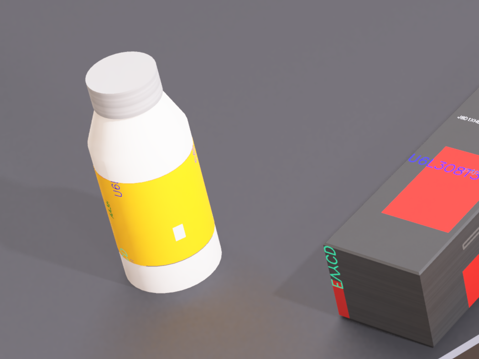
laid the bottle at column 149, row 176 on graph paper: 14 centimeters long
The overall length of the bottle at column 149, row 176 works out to 14 centimeters.
